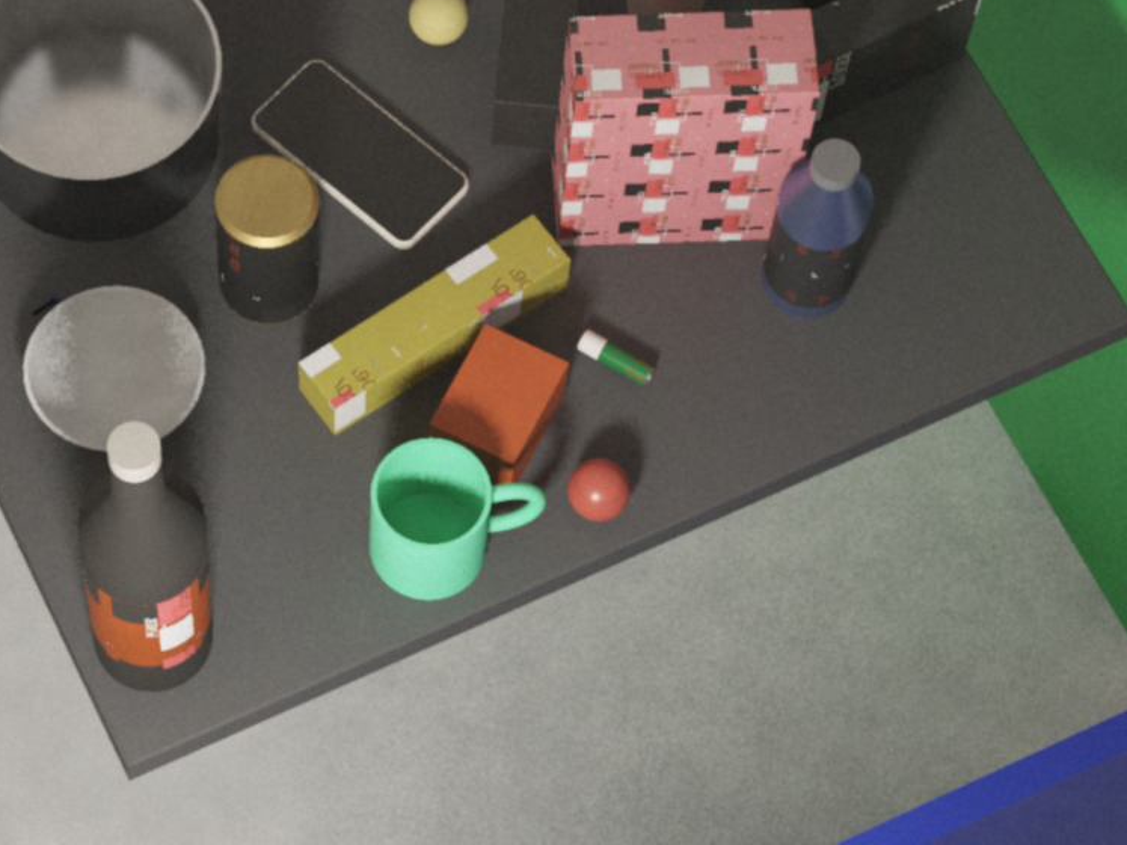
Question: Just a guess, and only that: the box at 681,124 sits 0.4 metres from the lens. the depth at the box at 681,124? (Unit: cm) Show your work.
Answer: Physical size ~ 15.9 cm
Opposite edges: (557, 131), (812, 123)
Size in pixels = sqrt((812 - 557)**2 + (131 - 123)**2) = 255 px
Focal length ~ 3990 px
Distance from the camera = focal length * physical size / size in pixels = 3990 * 15.9 / 255 = 248.8 cm
